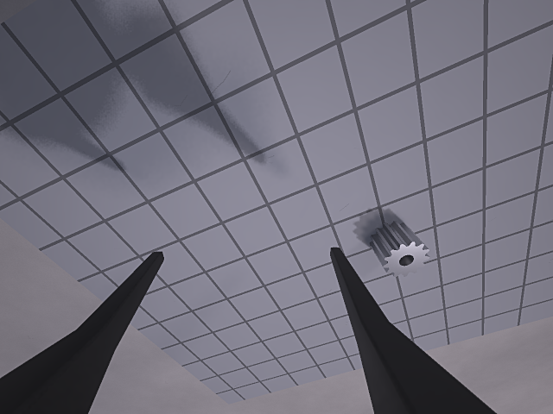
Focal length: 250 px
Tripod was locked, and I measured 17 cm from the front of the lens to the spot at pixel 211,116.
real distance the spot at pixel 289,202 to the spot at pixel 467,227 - 17.2 cm
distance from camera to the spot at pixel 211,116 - 17 cm
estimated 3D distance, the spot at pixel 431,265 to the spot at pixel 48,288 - 38.6 cm
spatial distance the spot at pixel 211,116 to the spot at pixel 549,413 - 79 cm
